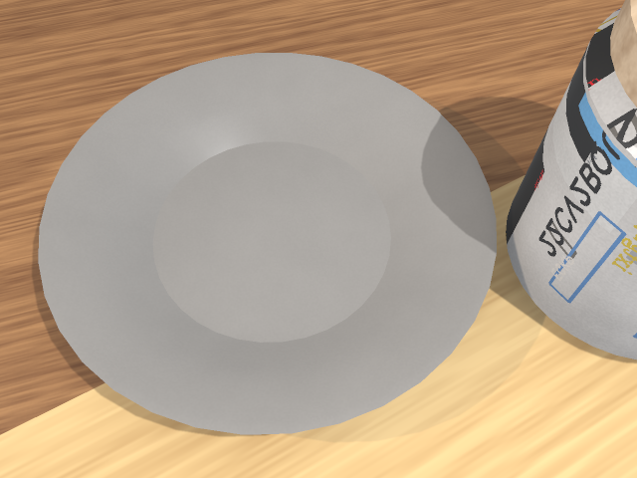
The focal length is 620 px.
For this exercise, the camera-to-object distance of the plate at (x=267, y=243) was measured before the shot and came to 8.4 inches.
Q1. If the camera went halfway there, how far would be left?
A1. 4.2 inches

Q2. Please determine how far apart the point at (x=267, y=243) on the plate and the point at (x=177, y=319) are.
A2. 1.6 inches

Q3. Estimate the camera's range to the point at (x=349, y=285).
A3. 8.1 inches

